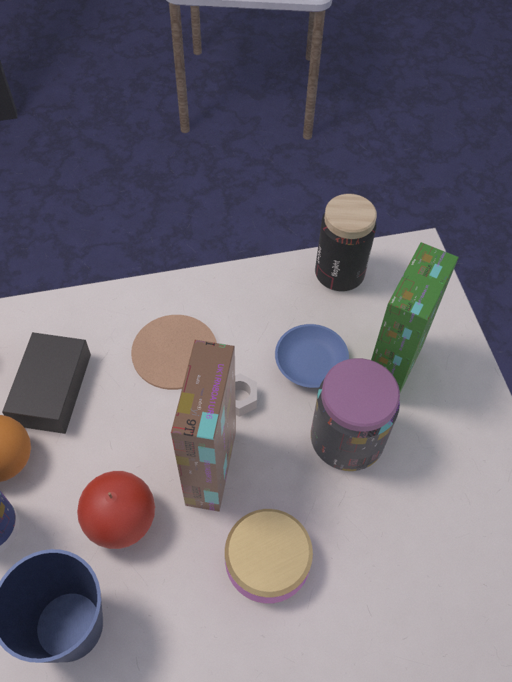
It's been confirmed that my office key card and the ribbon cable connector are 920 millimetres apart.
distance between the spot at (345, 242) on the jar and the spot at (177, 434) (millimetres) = 332
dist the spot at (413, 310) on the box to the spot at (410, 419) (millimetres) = 178
